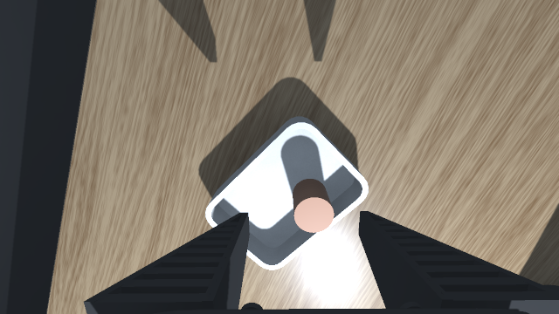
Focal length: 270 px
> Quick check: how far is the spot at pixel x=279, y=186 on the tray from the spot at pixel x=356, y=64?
about 10.1 cm
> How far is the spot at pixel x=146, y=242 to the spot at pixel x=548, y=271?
about 33.7 cm
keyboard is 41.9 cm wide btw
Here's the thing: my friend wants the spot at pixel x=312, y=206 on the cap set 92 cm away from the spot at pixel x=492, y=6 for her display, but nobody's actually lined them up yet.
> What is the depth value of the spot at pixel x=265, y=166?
about 19.5 cm
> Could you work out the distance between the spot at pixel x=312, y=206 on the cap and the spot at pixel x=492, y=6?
about 16.7 cm
